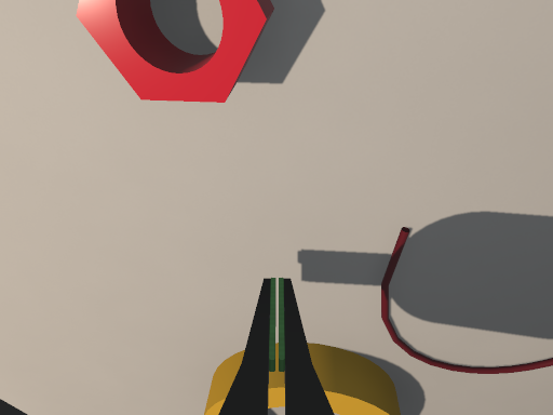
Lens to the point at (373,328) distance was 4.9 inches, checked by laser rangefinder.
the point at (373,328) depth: 4.9 inches
